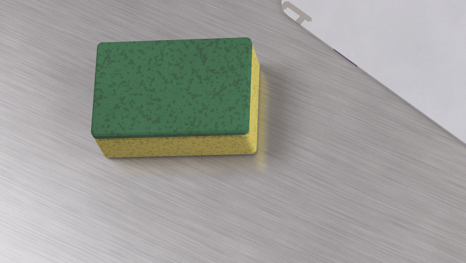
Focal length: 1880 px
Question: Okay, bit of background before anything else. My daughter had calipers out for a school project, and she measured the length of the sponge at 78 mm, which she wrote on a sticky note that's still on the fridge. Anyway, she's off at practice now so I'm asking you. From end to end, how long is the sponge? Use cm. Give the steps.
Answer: Actual size = 7.8 cm (your figure)
No estimate is needed, so the answer is 7.8 cm.
